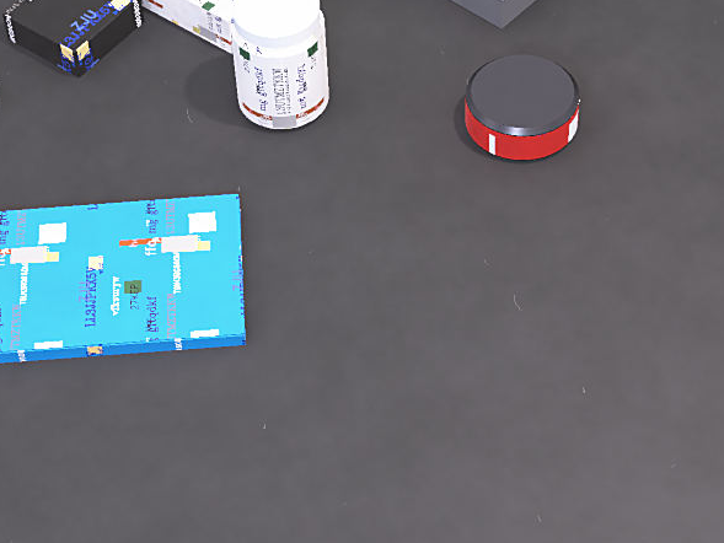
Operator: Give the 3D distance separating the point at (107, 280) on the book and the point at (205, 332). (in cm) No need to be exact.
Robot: 9 cm
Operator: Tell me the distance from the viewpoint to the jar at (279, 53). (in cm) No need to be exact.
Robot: 150 cm
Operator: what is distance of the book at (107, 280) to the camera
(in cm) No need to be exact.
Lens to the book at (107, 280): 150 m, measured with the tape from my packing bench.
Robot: That 150 m doesn't fit this picture. I'd estimate 146 cm.
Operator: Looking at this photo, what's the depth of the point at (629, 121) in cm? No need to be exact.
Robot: 156 cm
